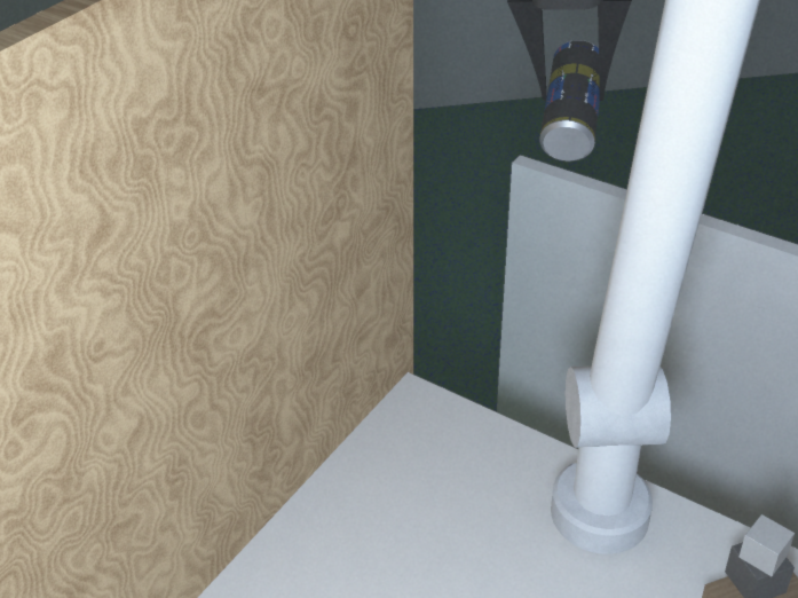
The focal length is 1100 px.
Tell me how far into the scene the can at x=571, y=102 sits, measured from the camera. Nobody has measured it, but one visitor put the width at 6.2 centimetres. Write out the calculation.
Actual size ~ 5.2 cm
Opposite edges: (547, 96), (599, 104)
Size in pixels = sqrt((599 - 547)**2 + (104 - 96)**2) = 53 px
Distance from the camera = focal length * actual size / size in pixels = 1100 * 5.2 / 53 = 107.9 cm
